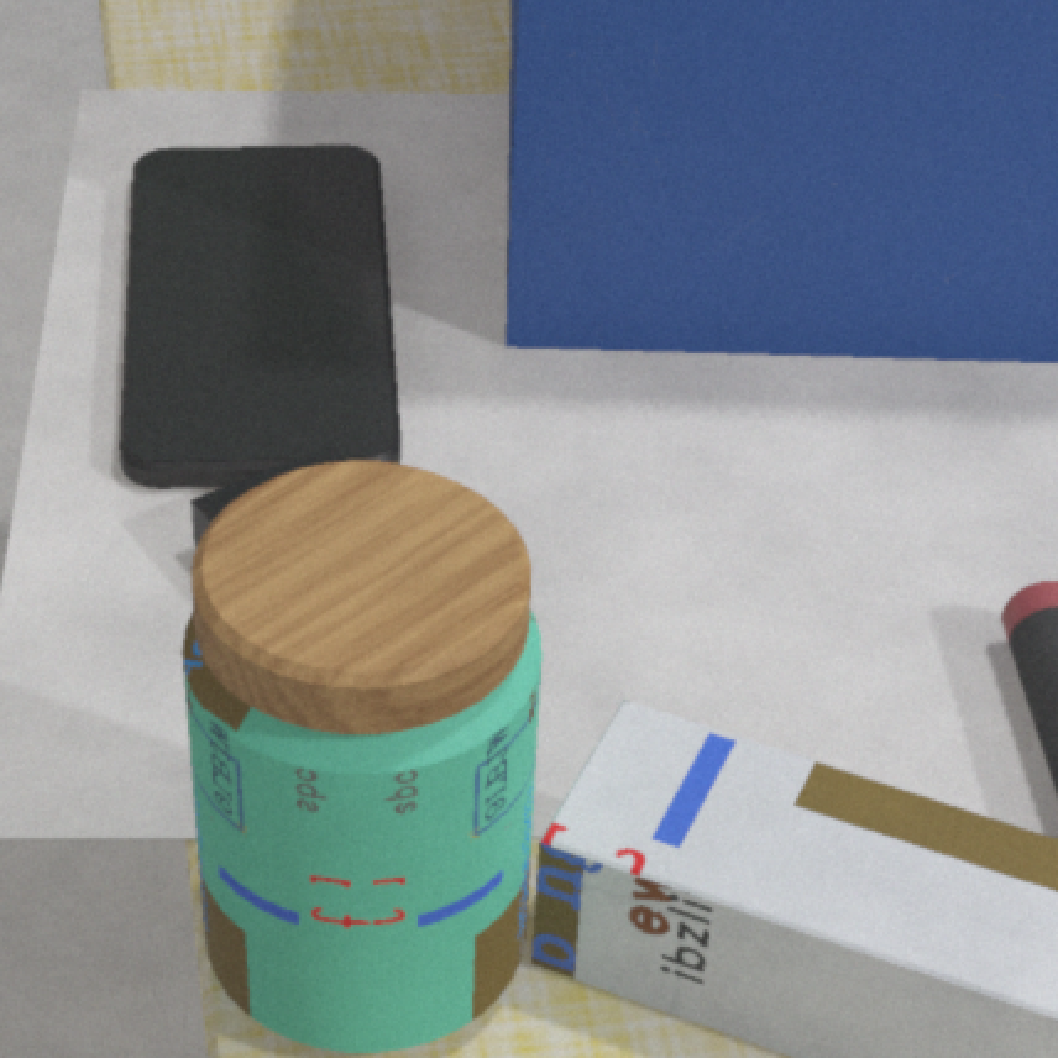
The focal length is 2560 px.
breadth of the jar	6.2 cm
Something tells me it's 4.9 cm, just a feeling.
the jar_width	6.2 cm
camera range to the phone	66 cm
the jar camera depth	44 cm
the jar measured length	11.3 cm
